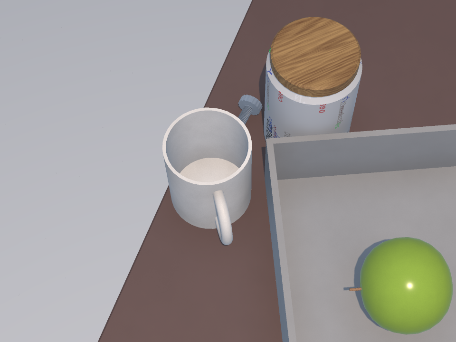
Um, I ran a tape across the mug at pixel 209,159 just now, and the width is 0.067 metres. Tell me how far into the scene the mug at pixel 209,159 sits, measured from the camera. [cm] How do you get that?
True size = 6.7 cm, as given
Endpoints: (167, 176), (251, 176)
Size in the image = 251 − 167 = 84 px
Focal length ≈ 810 px
Depth = focal length × true size ÷ size in the image = 810 × 6.7 ÷ 84 = 64.6 cm
